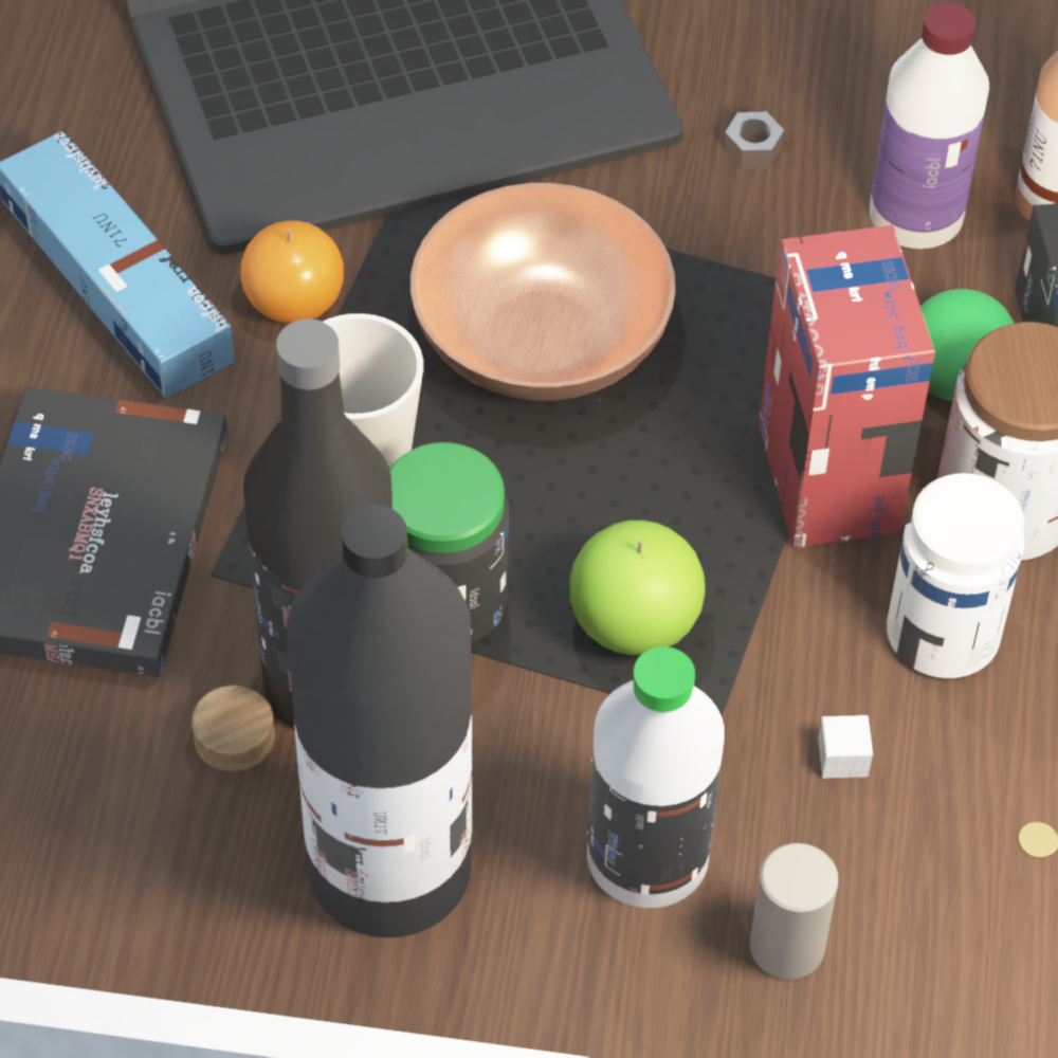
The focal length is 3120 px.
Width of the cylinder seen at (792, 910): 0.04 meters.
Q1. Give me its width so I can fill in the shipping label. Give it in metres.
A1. 0.04 meters

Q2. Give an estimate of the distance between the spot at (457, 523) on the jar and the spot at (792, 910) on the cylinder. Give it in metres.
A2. approx. 0.29 meters

